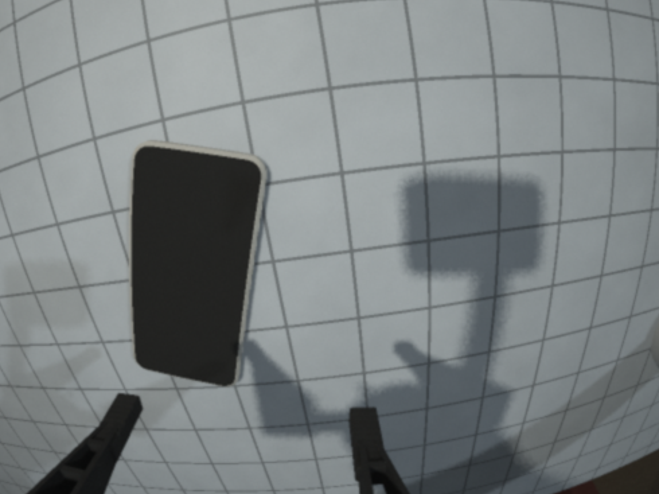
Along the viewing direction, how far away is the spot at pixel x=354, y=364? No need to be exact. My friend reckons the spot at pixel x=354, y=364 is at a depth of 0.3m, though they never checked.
About 0.24m.
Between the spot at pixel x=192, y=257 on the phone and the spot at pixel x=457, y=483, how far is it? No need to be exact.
Roughly 0.29m in a straight line.
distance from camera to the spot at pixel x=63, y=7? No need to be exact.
0.15m, roughly.
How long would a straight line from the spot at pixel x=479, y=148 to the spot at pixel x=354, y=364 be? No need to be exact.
I get 0.14m.
